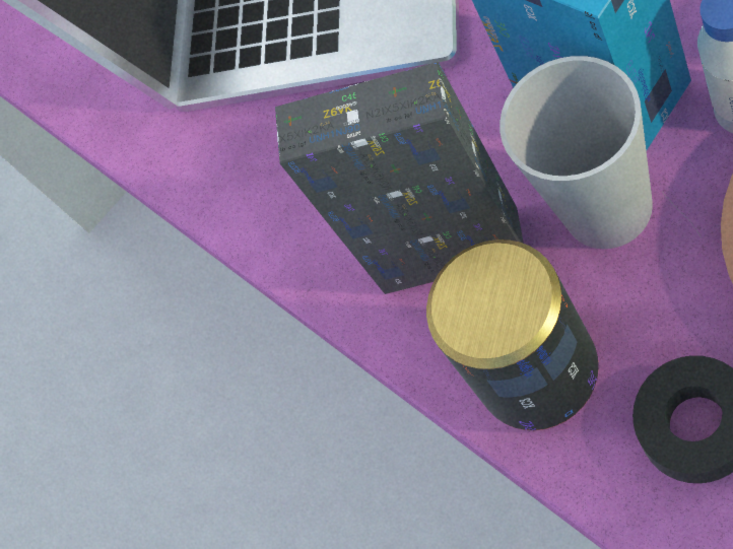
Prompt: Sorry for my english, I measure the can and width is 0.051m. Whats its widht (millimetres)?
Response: 51 mm.

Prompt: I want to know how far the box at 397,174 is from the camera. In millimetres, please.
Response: About 567 mm.

